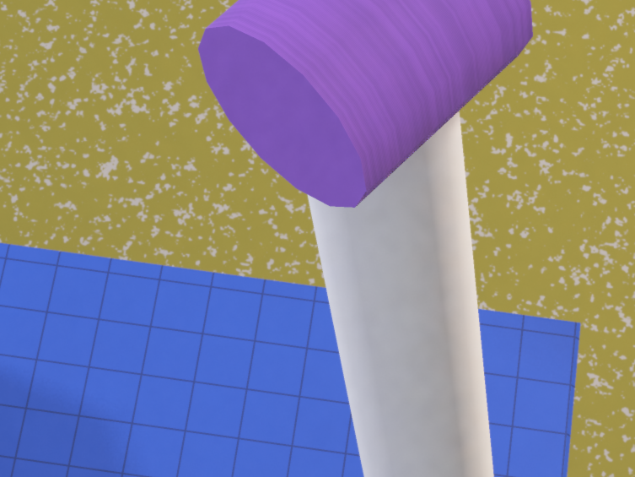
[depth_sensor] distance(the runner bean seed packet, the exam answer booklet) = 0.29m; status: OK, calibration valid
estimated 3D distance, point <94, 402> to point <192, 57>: 0.93m
